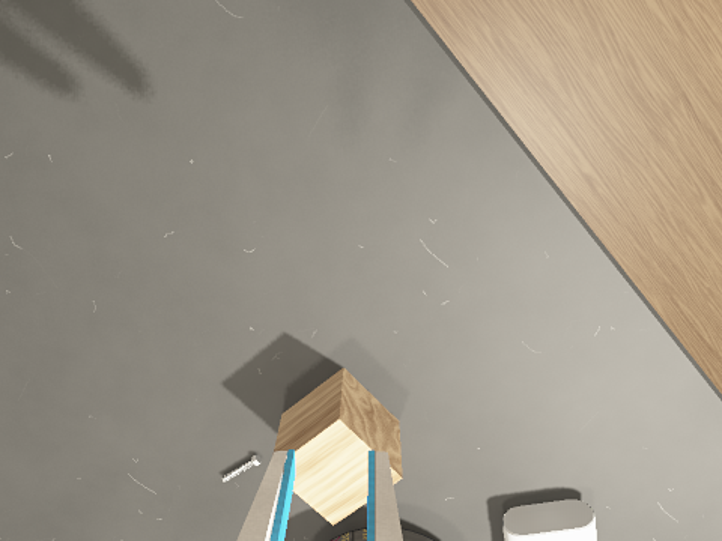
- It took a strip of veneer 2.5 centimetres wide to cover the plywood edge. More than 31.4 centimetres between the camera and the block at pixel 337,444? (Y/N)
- N
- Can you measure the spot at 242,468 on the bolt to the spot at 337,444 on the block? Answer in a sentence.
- That's roughly 7.1 centimetres.
